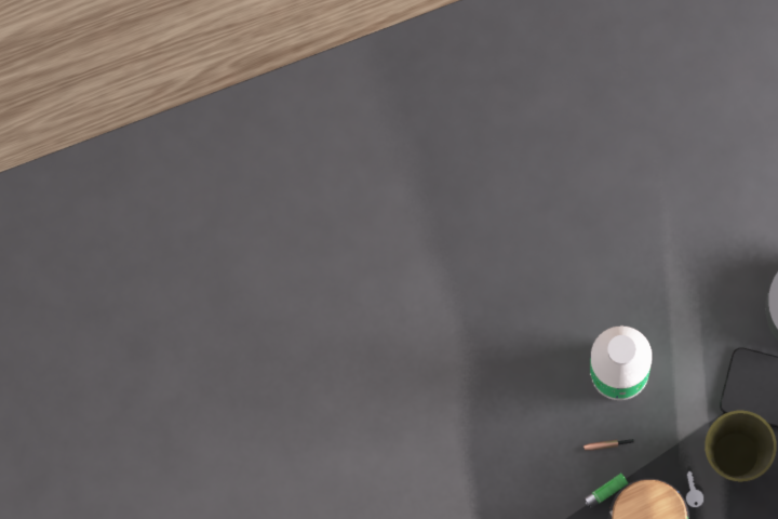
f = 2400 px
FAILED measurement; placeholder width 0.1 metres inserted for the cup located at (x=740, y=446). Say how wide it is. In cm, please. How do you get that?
Depth ≈ 262.1 cm
Edge pixels: (705, 446), (776, 446)
Size in the image = 776 - 705 = 71 px
True size = depth · size in the image / focal length = 262.1 · 71 / 2400 = 7.8 cm
